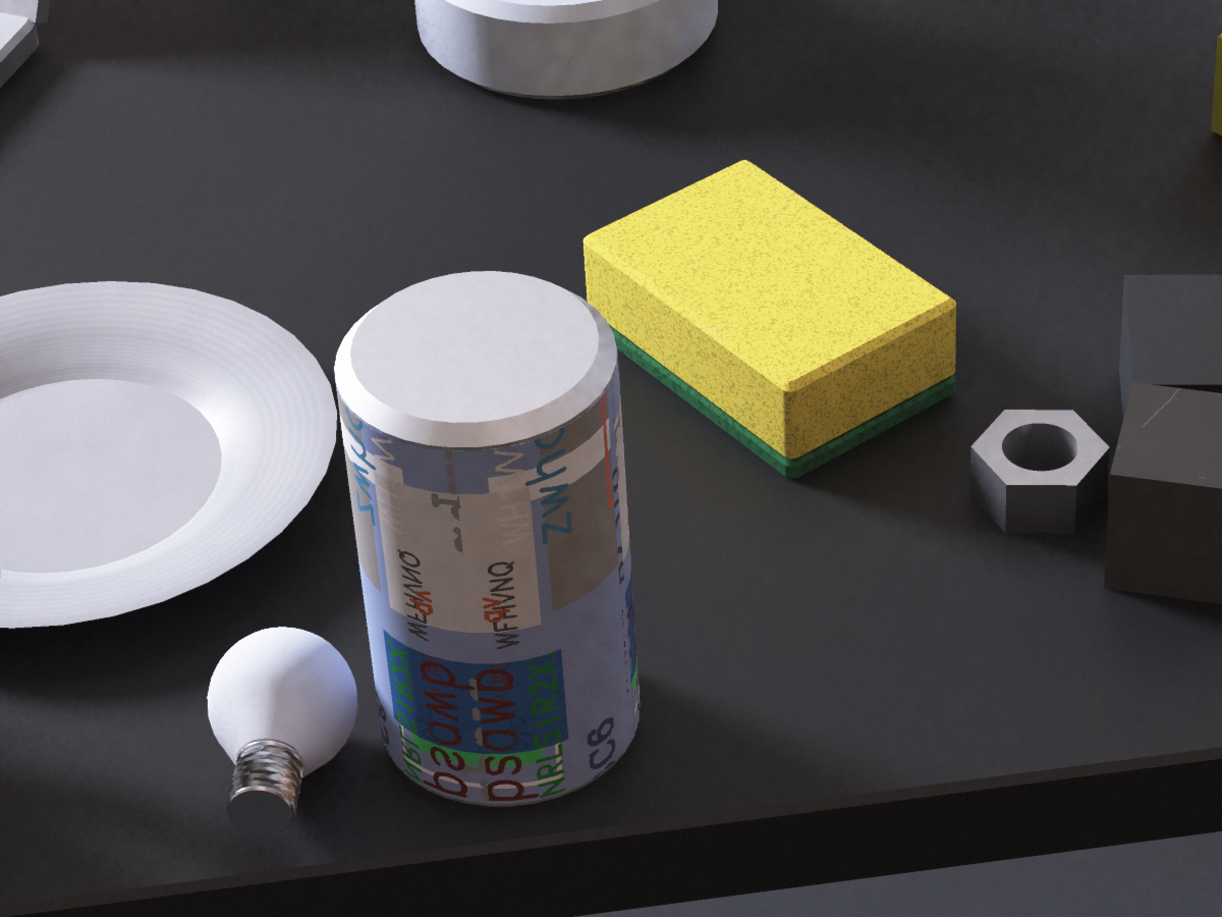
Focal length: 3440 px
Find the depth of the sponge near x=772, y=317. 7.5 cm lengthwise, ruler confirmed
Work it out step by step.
Physical size = 7.5 cm (from the question)
Edges: (636, 211), (907, 417)
Size in the image = sqrt((907 - 636)^2 + (417 - 211)^2) = 340 px
Distance = focal length * physical size / size in the image = 3440 * 7.5 / 340 = 75.9 cm
